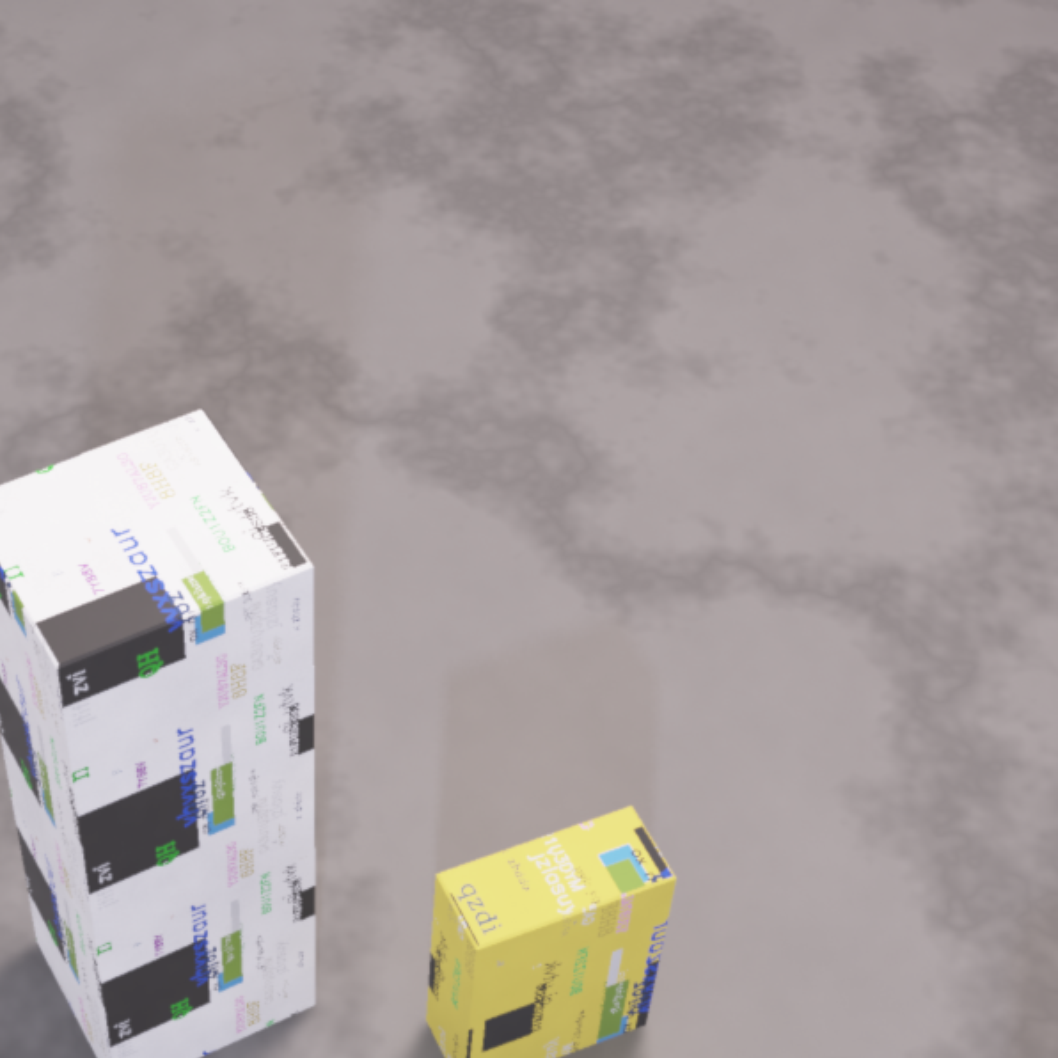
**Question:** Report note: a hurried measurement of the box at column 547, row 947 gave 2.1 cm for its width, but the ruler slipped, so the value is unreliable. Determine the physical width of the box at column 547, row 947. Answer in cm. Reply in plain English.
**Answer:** Approximately 8.4 centimeters.

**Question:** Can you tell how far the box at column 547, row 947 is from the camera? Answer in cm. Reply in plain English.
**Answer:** Maybe 69.7 centimeters.

